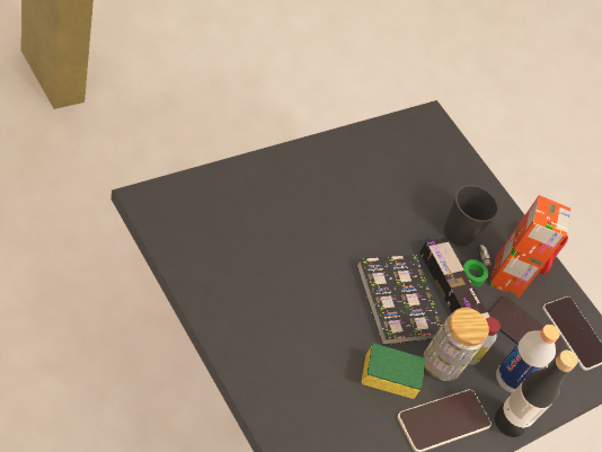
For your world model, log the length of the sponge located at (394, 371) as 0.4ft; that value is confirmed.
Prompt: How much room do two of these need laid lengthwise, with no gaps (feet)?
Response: 0.8ft.

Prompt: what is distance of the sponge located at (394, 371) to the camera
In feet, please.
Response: Approximately 6.5ft.

